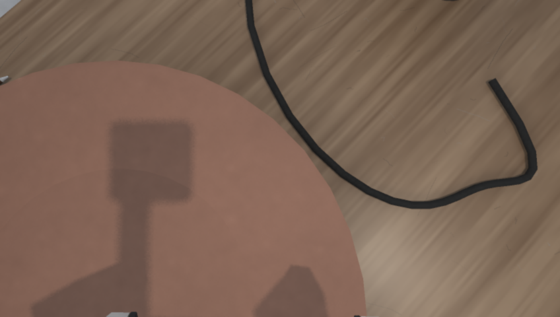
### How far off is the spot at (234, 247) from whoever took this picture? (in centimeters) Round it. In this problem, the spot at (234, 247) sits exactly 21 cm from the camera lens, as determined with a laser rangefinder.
21

